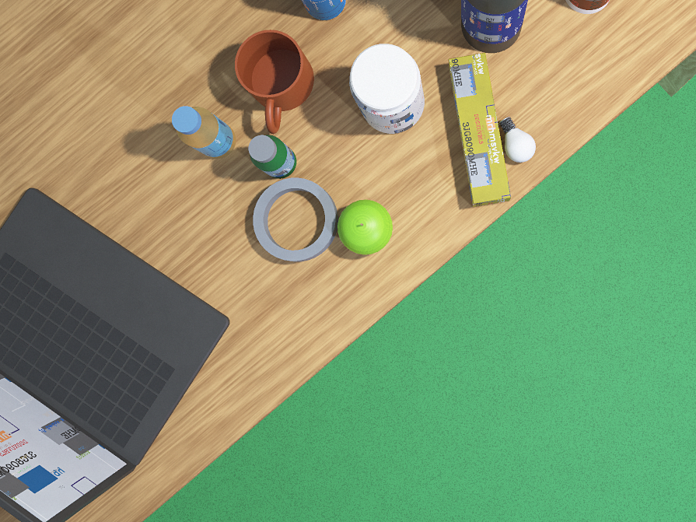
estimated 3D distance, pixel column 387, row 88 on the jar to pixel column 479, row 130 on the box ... 6 inches
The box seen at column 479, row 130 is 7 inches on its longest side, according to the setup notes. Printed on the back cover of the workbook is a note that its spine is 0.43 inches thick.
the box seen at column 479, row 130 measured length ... 7 inches
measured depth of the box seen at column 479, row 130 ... 40 inches
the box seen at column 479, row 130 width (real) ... 2 inches
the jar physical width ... 3 inches
